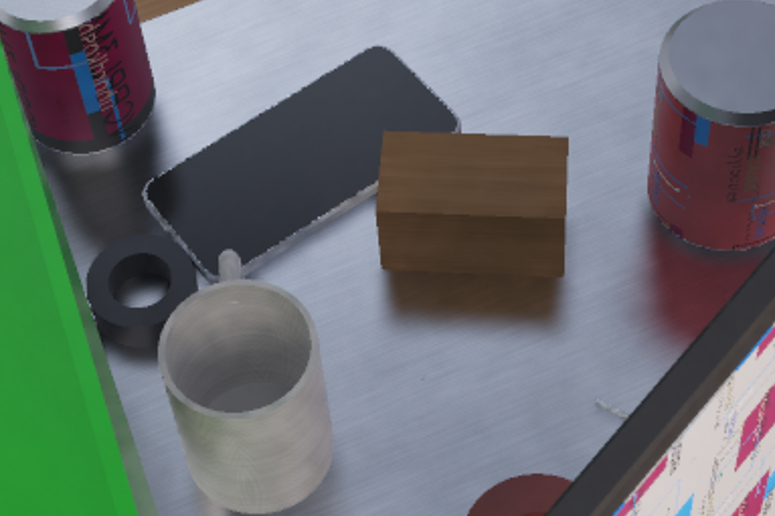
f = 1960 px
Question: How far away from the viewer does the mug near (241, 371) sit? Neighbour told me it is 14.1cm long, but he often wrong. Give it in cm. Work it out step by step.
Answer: True size ~ 11.4 cm
Edge pixels: (218, 271), (278, 511)
Apparent size = sqrt((278 - 218)**2 + (511 - 271)**2) = 247 px
Depth = focal length * true size / apparent size = 1960 * 11.4 / 247 = 90.5 cm
